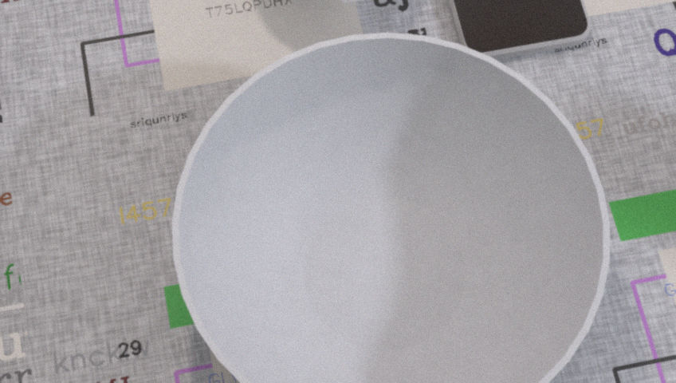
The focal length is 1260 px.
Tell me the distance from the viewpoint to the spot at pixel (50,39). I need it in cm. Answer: 67 centimetres
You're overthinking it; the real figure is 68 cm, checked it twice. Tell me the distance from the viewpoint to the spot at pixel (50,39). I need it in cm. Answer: 68 centimetres
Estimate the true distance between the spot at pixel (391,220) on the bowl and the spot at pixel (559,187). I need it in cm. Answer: 8.8 centimetres
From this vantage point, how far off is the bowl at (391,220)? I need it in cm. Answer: 63.7 centimetres
